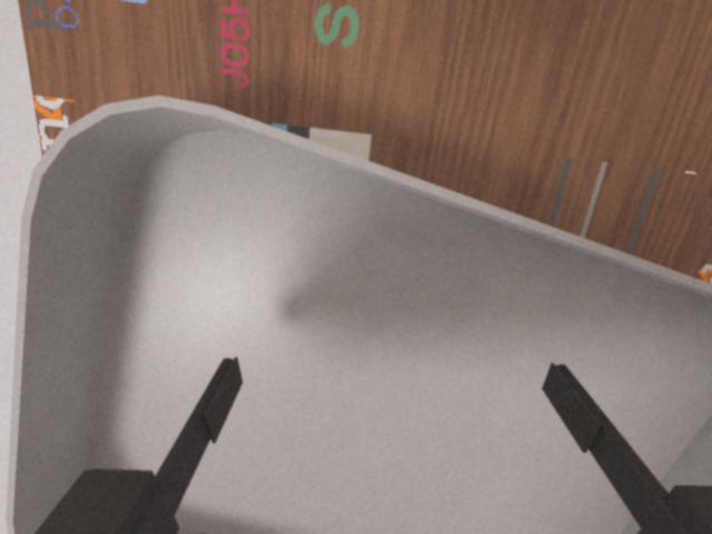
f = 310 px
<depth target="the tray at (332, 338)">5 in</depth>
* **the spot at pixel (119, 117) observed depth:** 3 in
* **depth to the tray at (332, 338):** 5 in
